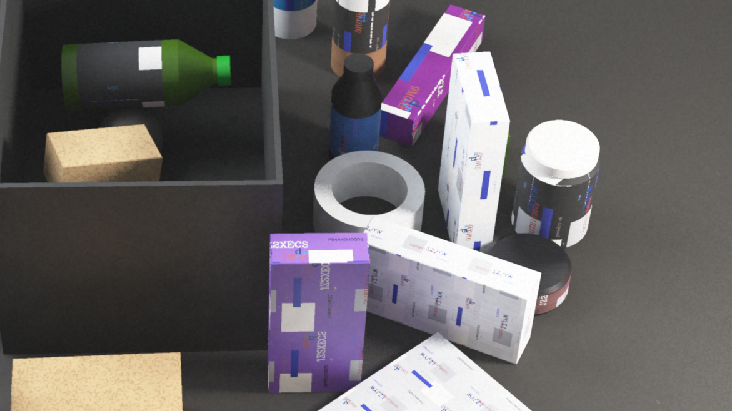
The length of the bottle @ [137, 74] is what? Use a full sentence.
The longest visible dimension of the bottle @ [137, 74] is 17 cm.

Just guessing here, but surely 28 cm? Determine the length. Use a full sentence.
The span of the bottle @ [137, 74] along its longest direction is 17 cm.

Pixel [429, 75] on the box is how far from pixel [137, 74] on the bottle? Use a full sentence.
The Euclidean distance from pixel [137, 74] on the bottle to pixel [429, 75] on the box measures 33 cm.

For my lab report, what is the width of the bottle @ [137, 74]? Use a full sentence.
The physical width of the bottle @ [137, 74] comes out to 7 cm.

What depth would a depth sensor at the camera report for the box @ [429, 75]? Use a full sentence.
Relative to the camera, the box @ [429, 75] sits at a depth of 199 cm.

